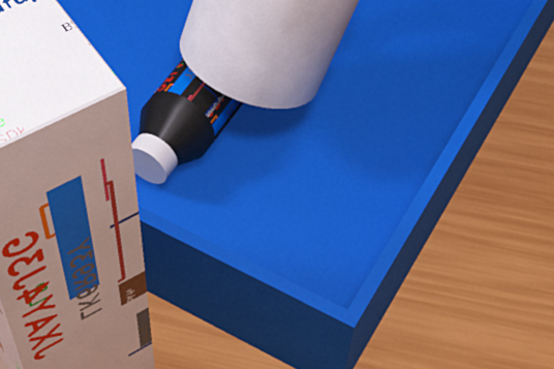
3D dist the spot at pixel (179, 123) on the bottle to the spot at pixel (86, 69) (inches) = 12.8
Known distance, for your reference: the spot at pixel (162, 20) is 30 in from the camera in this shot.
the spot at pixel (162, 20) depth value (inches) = 30
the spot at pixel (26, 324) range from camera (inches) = 15.1
